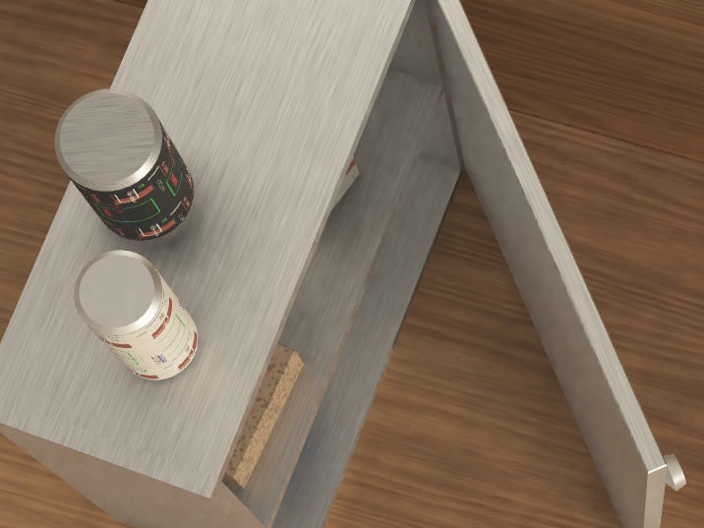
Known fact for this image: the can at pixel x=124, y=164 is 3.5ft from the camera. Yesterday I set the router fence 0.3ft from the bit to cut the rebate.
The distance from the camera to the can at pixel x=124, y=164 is 3.5ft.
